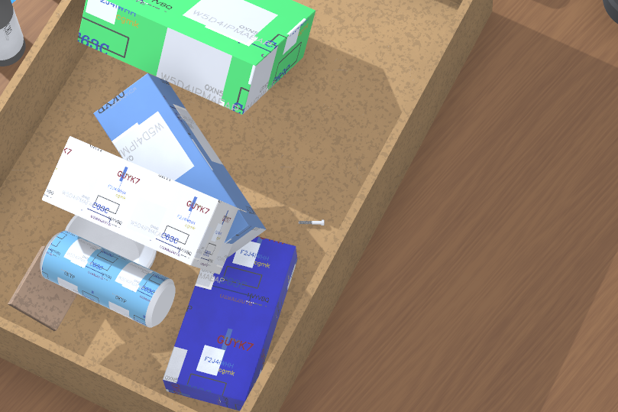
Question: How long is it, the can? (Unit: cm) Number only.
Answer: 14

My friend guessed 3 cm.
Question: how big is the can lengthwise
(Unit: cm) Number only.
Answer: 14

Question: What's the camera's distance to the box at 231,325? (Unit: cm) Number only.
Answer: 230

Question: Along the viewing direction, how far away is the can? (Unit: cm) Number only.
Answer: 223

